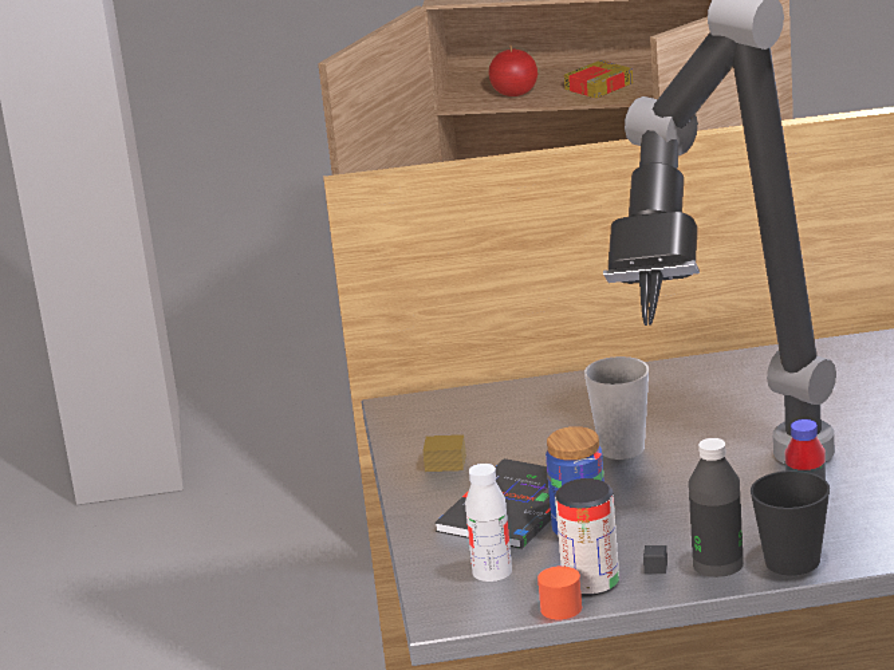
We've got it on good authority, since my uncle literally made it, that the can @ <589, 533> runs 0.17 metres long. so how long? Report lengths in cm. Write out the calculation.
Real size ≈ 17.0 cm (given)
Answer: 17.0 cm
